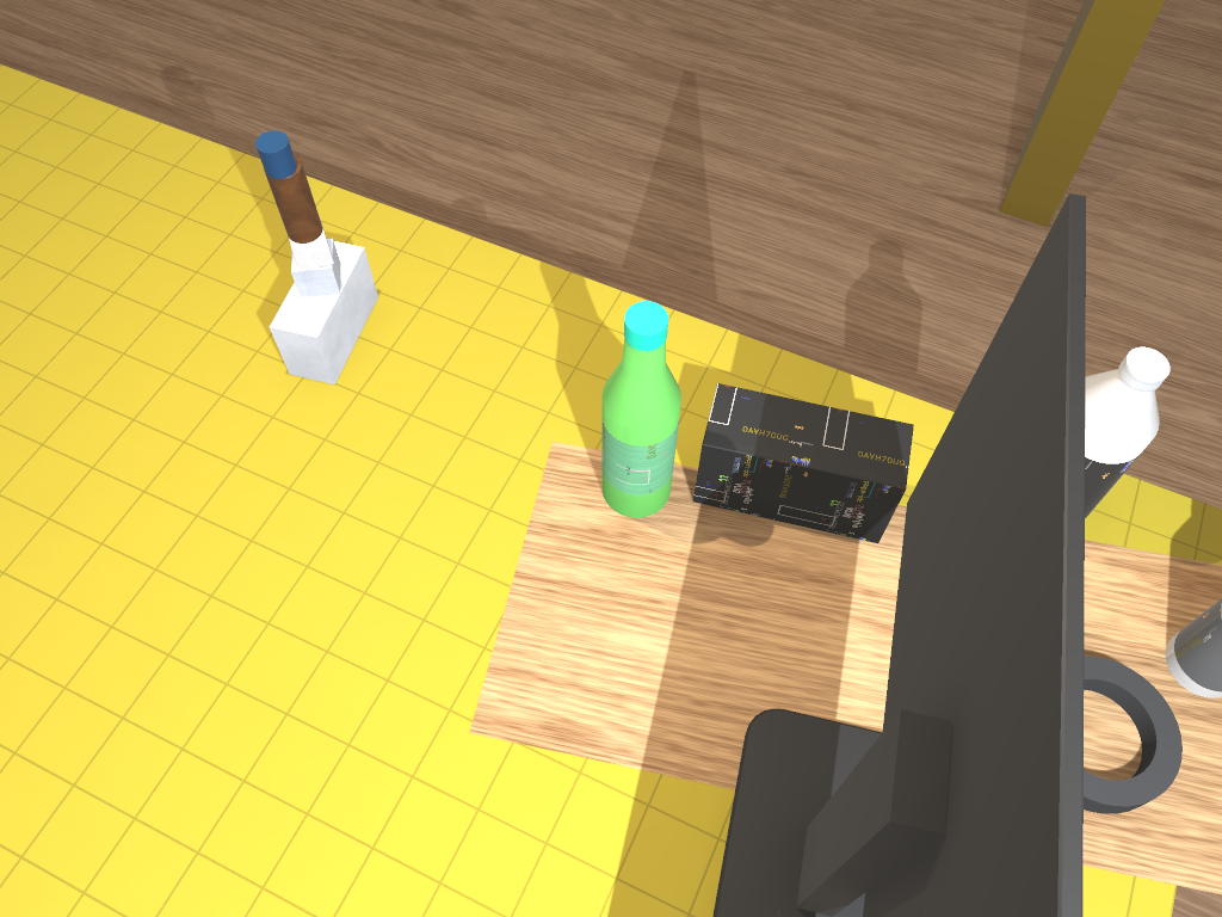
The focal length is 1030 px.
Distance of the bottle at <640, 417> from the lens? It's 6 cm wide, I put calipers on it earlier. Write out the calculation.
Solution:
Actual span = 6.0 cm (your figure)
Endpoints: (603, 407), (679, 411)
Apparent span = sqrt((679 - 603)^2 + (411 - 407)^2) = 76 px
Distance from the camera = focal length * actual span / apparent span = 1030 * 6.0 / 76 = 81.3 cm
